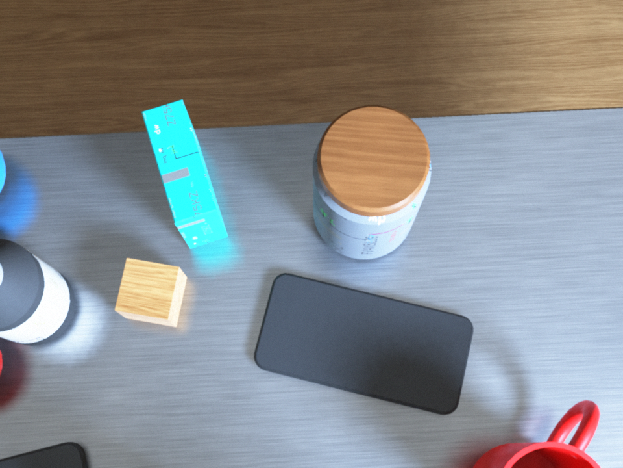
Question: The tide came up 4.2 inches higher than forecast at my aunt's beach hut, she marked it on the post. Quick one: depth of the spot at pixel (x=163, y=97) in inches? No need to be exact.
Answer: 53

